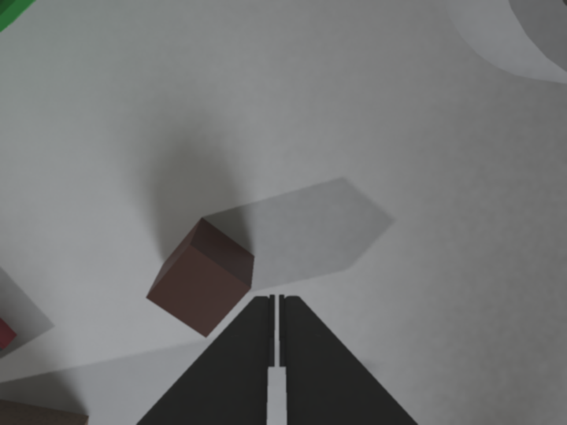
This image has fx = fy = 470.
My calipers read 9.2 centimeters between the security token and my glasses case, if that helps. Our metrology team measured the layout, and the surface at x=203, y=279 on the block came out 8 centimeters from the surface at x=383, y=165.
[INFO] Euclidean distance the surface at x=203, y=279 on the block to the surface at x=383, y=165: 8 centimeters
